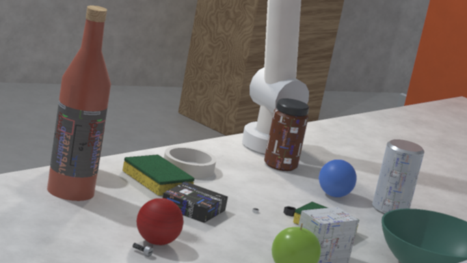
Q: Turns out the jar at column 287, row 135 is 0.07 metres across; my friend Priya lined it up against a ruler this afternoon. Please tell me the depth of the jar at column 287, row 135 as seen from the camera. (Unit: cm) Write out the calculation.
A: Actual span = 7.0 cm (from the question)
Edge pixels: (270, 131), (303, 138)
Span in the image = sqrt((303 - 270)^2 + (138 - 131)^2) = 34 px
Focal length ≈ 1220 px
Depth = focal length * actual span / span in the image = 1220 * 7.0 / 34 = 251.2 cm
